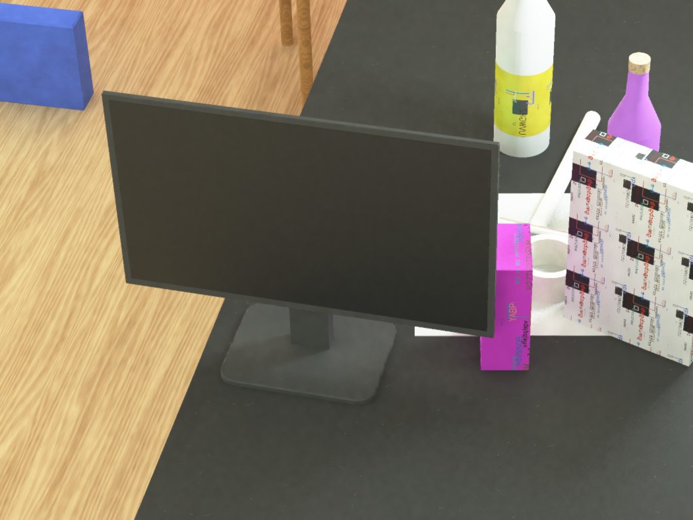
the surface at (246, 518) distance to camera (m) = 2.55
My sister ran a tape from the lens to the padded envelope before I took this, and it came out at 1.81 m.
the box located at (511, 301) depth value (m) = 2.66
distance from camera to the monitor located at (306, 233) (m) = 2.63
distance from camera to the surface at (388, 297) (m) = 2.67
